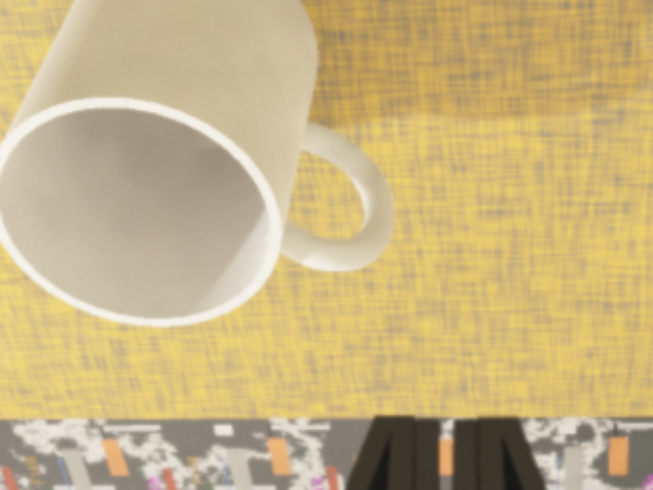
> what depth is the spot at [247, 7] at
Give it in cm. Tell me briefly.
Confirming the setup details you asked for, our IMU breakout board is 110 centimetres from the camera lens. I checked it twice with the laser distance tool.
40.9 centimetres or so.
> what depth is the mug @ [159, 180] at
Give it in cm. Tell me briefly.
Roughly 46.1 centimetres.
